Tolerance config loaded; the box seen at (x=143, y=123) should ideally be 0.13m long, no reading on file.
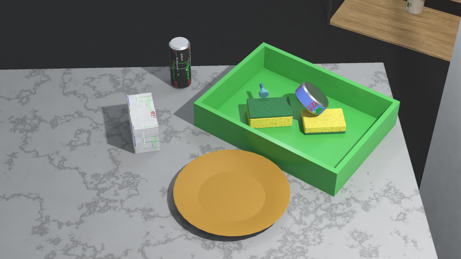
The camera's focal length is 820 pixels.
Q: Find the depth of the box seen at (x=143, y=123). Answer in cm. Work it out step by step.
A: Actual size ≈ 14.6 cm
Edge pixels: (138, 94), (148, 151)
Size in pixels = sqrt((148 - 138)^2 + (151 - 94)^2) = 58 px
Distance from the camera = focal length * actual size / size in pixels = 820 * 14.6 / 58 = 206.4 cm
